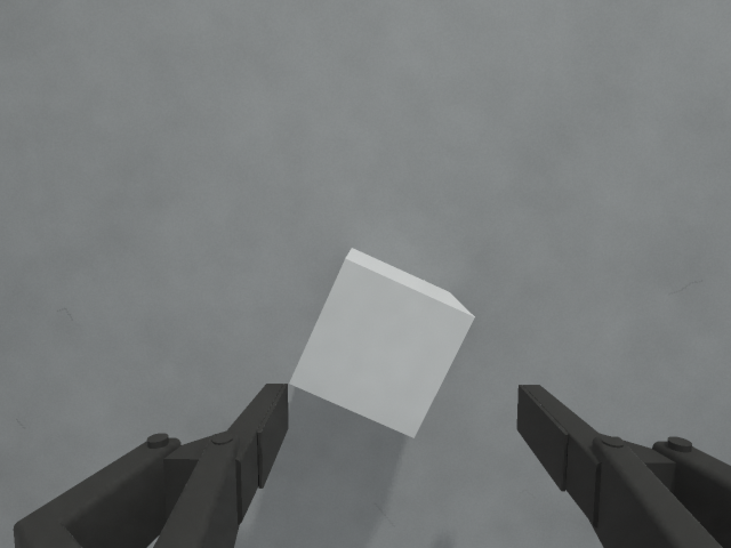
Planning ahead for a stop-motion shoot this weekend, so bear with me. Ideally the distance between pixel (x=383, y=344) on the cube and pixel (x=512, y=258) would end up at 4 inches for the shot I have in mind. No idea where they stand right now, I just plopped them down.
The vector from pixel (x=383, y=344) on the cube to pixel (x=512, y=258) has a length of 3 inches.
